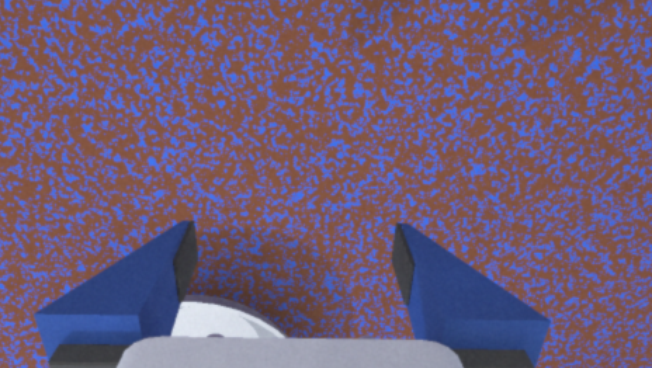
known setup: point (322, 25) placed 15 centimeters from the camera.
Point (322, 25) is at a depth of 15 centimeters.
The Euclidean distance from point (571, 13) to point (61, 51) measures 19 centimeters.
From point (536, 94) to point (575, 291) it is 11 centimeters.
